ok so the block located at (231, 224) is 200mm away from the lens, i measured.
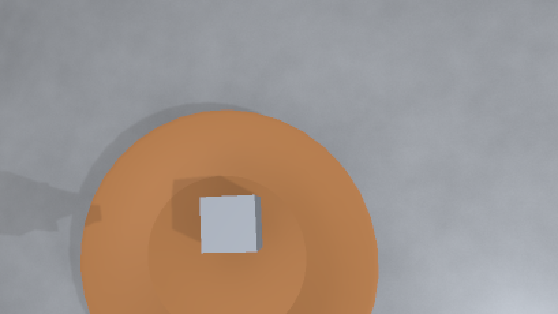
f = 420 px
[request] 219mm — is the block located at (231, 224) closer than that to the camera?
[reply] Yes
